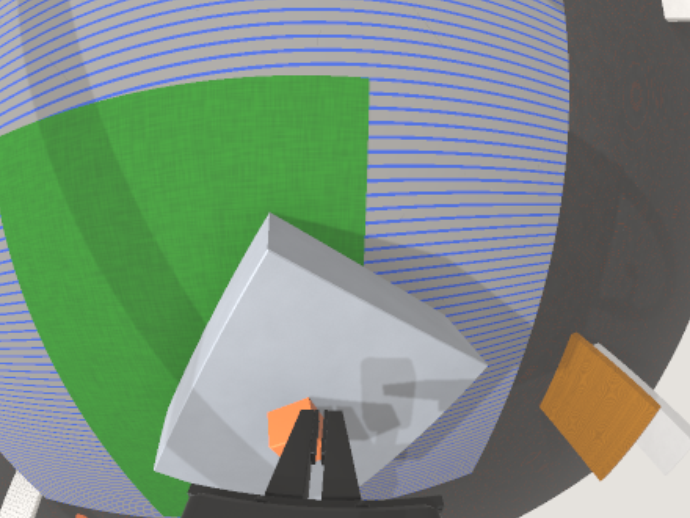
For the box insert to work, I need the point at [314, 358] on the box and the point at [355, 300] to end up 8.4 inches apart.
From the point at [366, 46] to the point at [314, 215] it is 4.7 inches.
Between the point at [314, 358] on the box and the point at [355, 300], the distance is 1.6 inches.
